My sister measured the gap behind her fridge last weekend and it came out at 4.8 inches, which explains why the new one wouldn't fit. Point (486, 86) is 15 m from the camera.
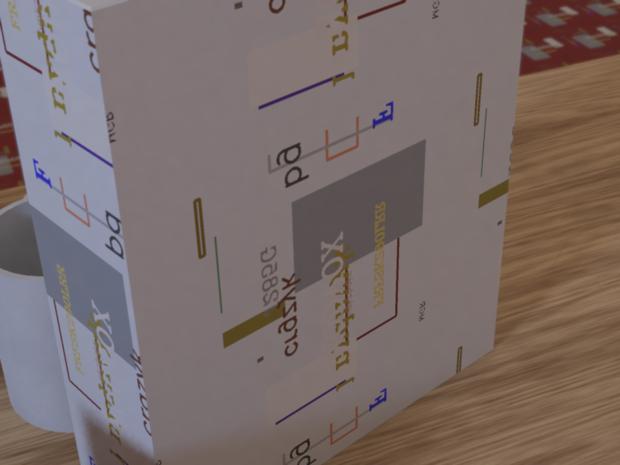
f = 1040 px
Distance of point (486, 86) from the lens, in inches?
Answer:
I think there's been a mix-up: it looks like 15.2 inches, not 15 m.
